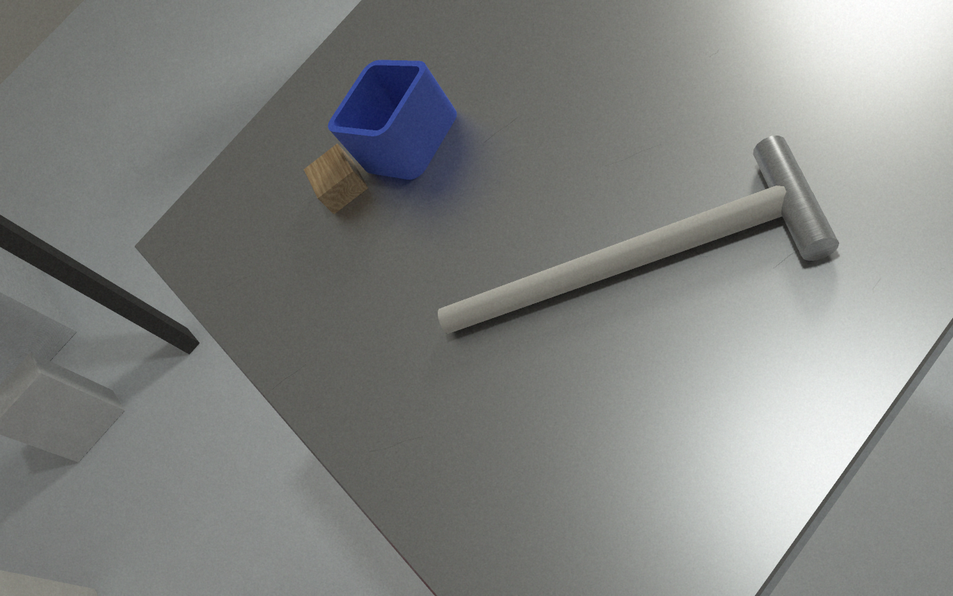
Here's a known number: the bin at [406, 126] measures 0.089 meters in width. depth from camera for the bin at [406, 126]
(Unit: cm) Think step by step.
Physical size ≈ 8.9 cm (from the question)
Opposite edges: (351, 88), (439, 146)
Apparent size = √((439 − 351)² + (146 − 88)²) = 105 px
Focal length ≈ 690 px
Distance = focal length × physical size ÷ apparent size = 690 × 8.9 ÷ 105 = 58.5 cm
